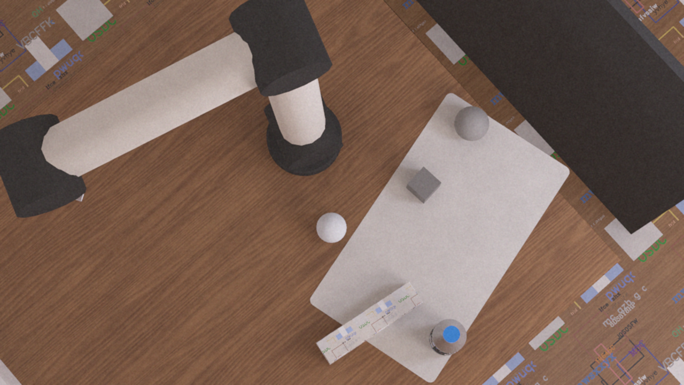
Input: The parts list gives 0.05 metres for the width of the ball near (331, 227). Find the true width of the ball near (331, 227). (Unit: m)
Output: 0.05 metres.
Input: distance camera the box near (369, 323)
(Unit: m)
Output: 2.48 metres.
